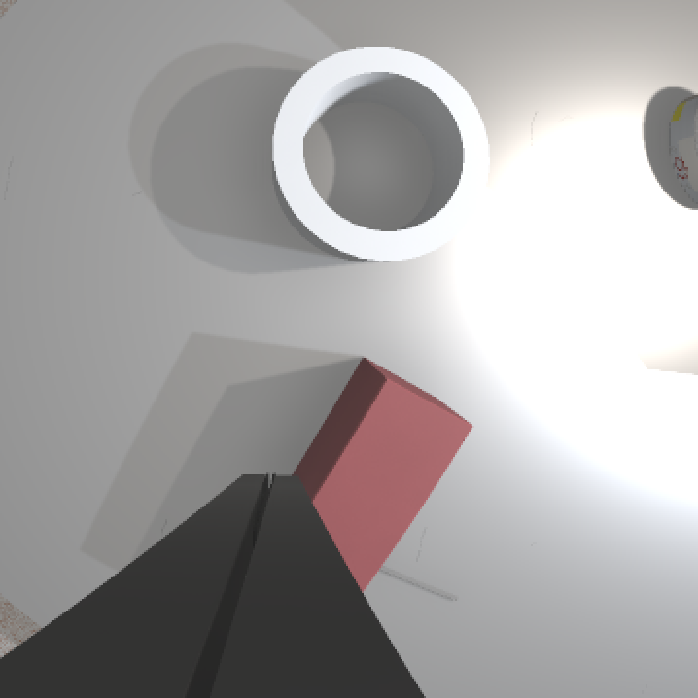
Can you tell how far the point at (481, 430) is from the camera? 309mm.
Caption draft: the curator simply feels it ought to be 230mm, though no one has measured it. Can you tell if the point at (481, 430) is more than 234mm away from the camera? Yes.
